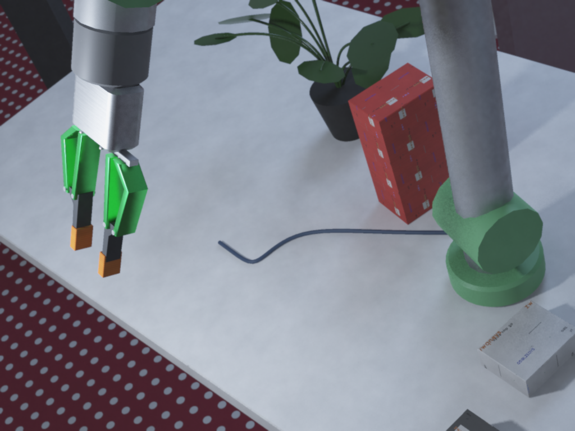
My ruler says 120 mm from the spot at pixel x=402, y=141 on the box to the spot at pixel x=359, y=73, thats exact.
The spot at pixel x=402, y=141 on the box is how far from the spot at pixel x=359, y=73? 120 mm
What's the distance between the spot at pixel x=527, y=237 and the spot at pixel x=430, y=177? 150 mm
